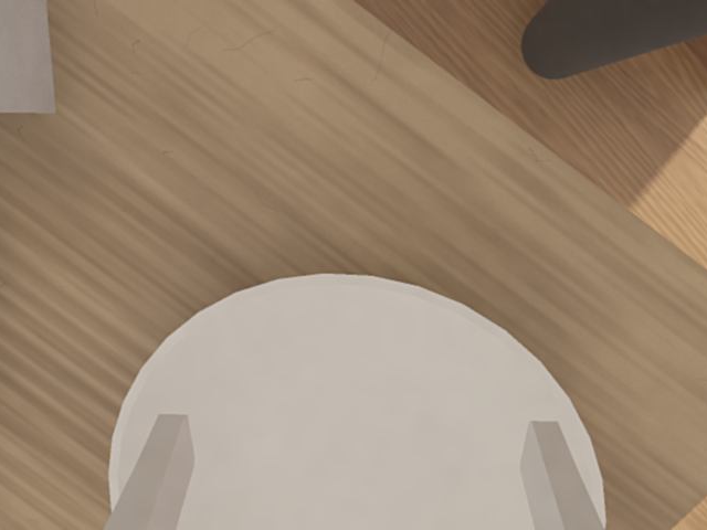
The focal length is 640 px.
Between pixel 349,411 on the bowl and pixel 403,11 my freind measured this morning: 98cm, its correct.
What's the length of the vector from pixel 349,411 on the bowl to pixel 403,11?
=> 98cm
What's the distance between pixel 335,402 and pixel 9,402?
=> approximately 16.5cm
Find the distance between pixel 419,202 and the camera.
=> approximately 26.7cm
